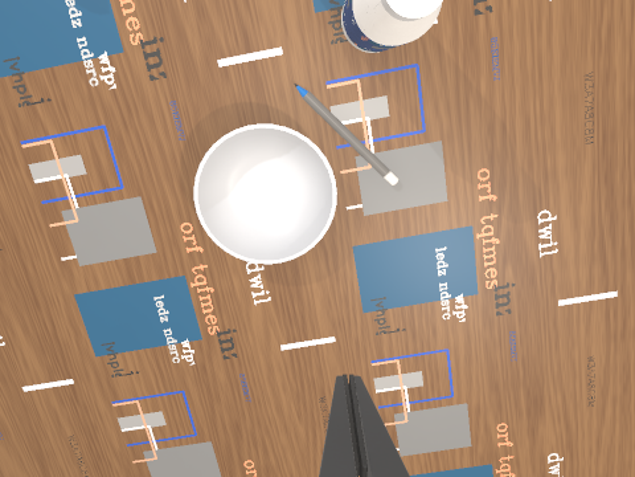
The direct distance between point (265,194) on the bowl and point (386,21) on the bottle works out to 7 inches.
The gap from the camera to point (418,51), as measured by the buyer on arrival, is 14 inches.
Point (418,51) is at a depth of 14 inches.
